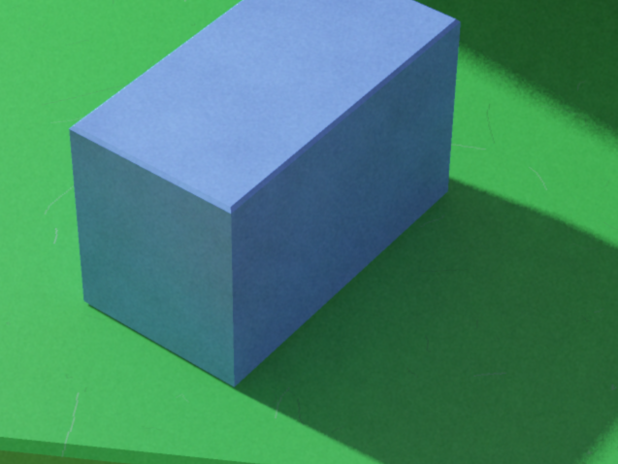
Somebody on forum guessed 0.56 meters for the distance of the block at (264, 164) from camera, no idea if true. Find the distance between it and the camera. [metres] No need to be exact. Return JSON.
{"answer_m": 0.42}
